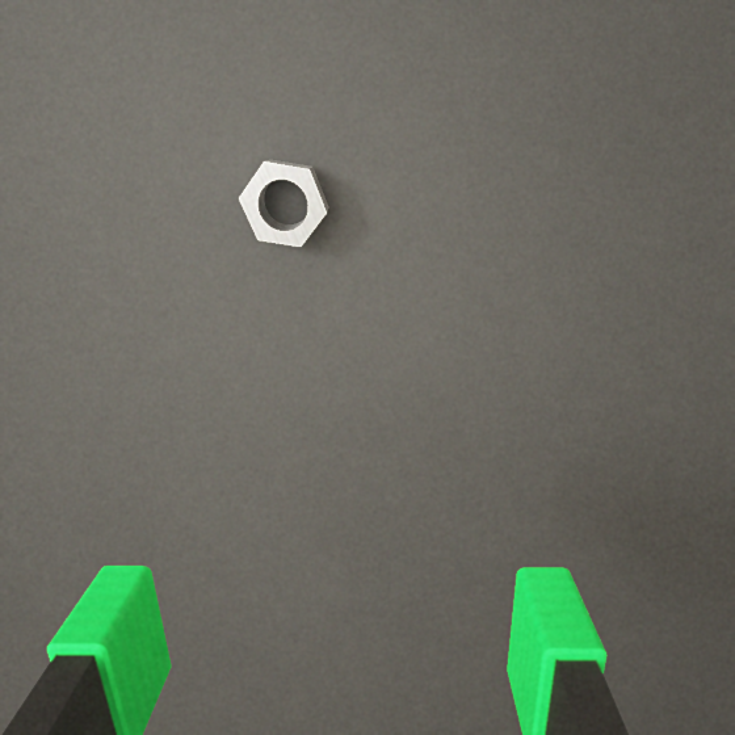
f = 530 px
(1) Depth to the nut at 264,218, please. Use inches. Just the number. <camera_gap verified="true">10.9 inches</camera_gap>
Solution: 10.9
